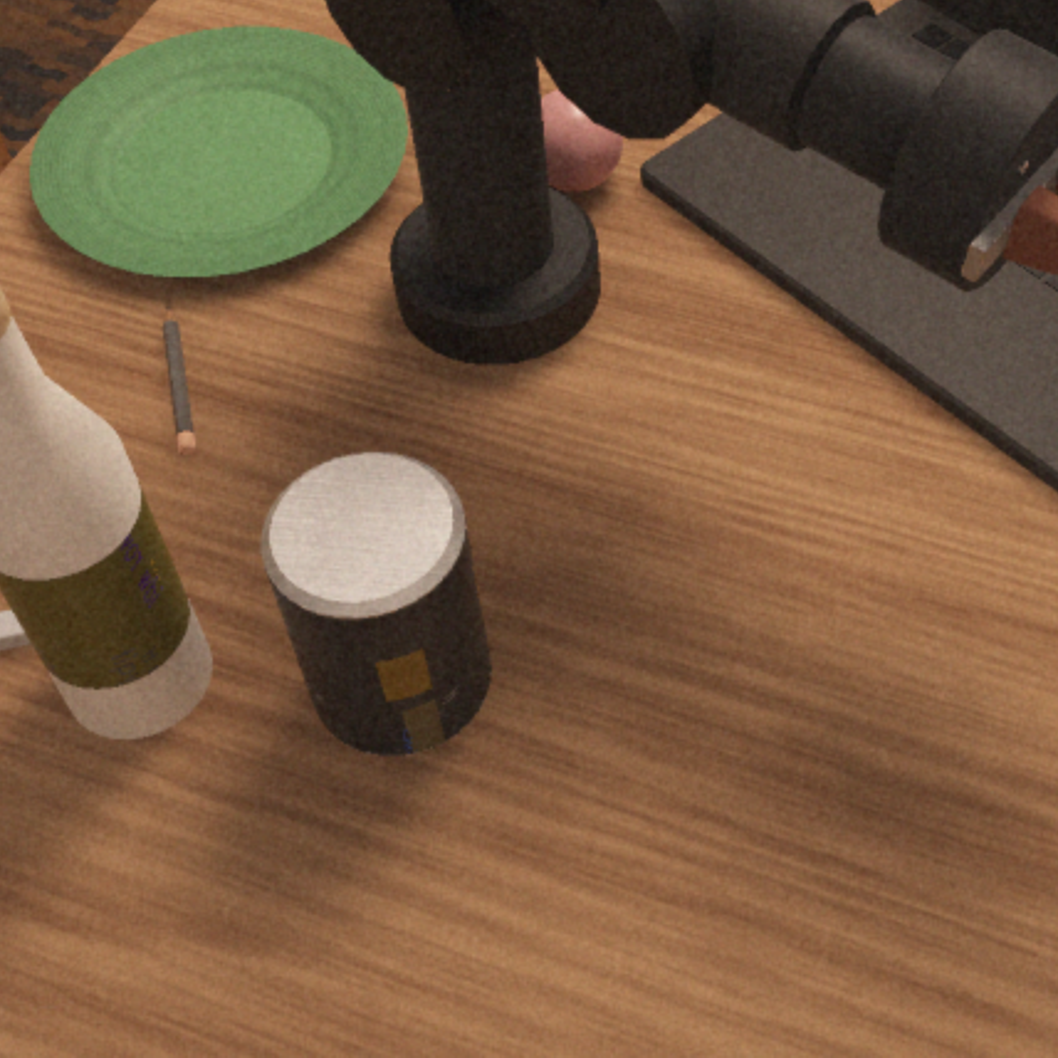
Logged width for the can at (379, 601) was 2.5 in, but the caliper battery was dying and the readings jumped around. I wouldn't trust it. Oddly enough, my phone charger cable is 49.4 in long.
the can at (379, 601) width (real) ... 2.7 in
